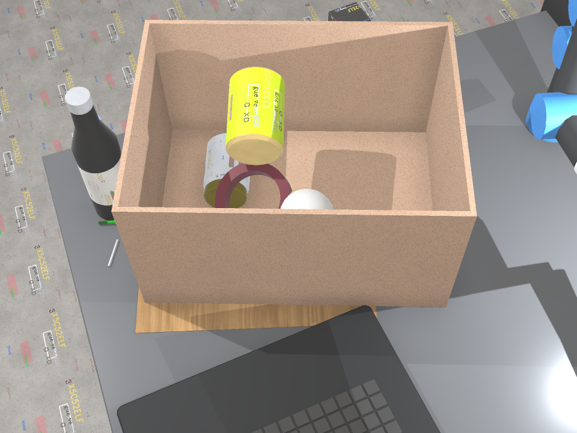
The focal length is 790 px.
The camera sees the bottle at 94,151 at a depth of 1000mm.
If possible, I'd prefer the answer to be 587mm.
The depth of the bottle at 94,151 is 1000mm.
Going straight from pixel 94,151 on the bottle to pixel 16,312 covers 1055mm.
